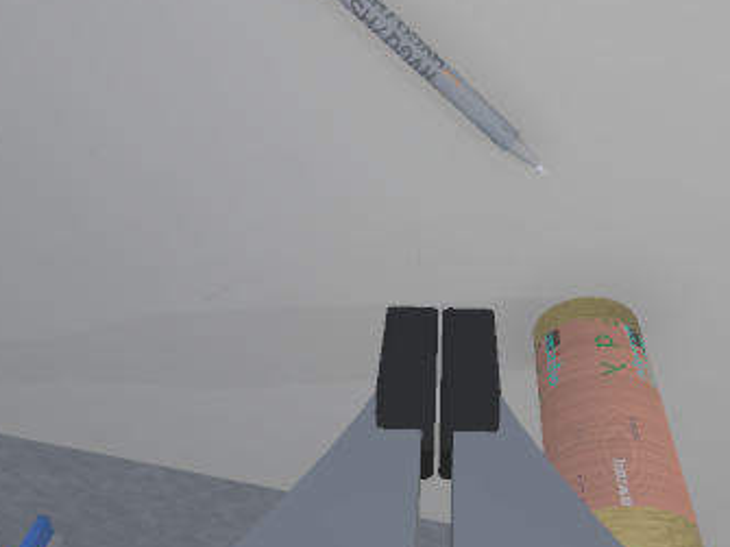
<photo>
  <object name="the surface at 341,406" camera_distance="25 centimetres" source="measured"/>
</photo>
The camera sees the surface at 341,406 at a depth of 25 centimetres.
